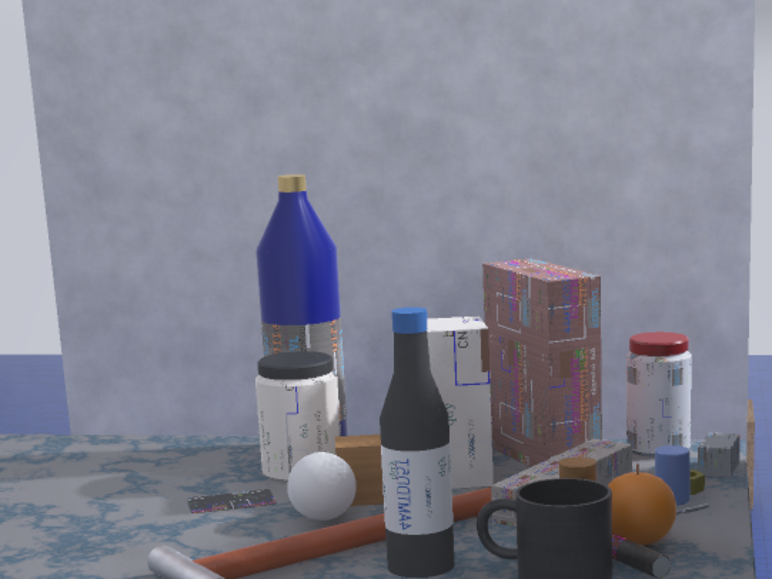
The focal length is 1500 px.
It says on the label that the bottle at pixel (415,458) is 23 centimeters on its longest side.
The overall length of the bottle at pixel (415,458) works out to 23 centimeters.
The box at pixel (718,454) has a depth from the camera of 154 centimeters.
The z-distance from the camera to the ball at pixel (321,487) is 141 centimeters.
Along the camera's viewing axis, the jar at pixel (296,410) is 153 centimeters out.
